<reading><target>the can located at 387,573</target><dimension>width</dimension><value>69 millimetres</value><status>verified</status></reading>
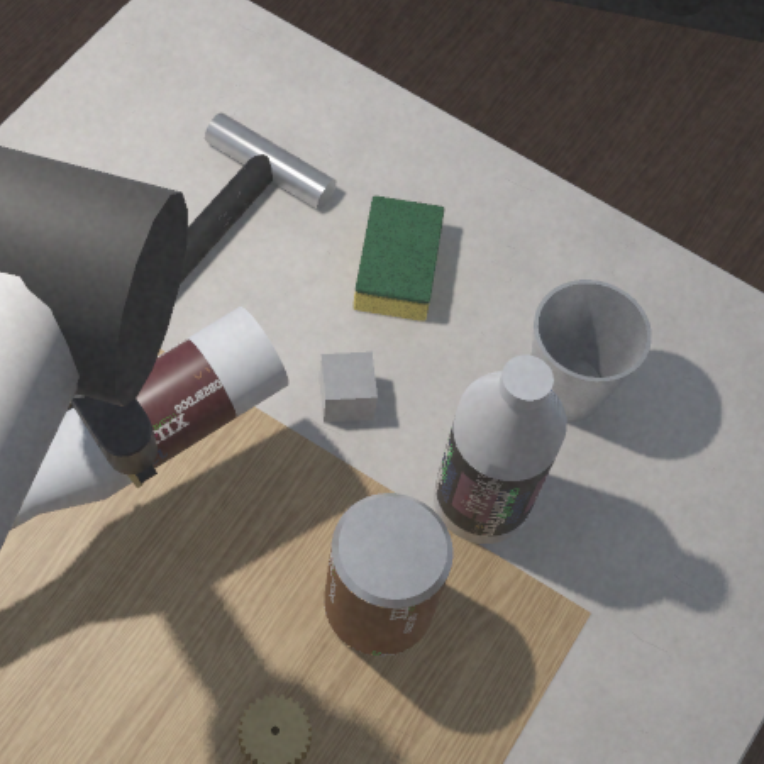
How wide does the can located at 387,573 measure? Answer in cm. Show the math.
Actual size: about 6.9 cm (given)
Answer: 6.9 cm
